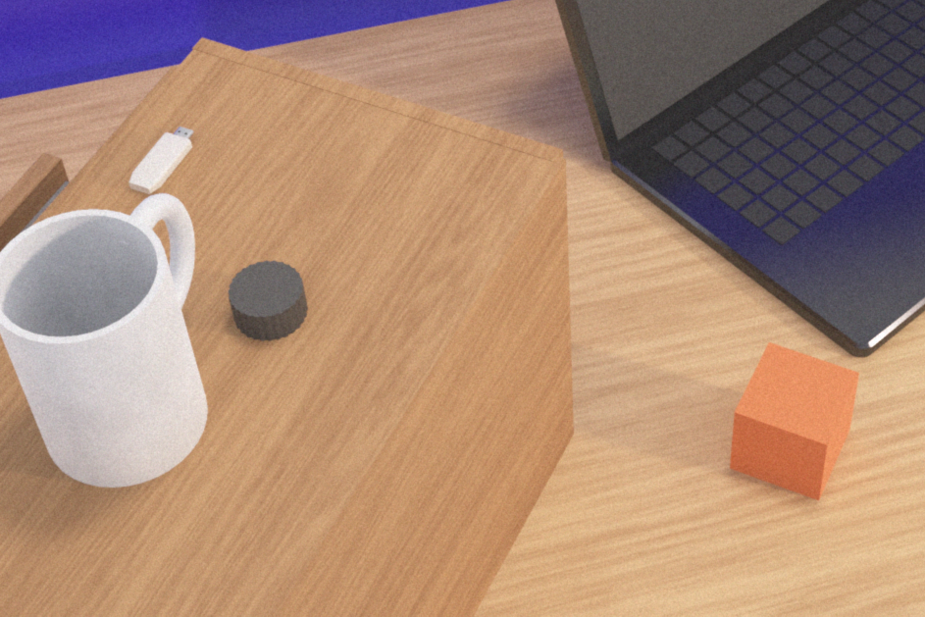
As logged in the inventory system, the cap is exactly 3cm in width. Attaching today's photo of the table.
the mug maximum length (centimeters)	11
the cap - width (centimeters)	3
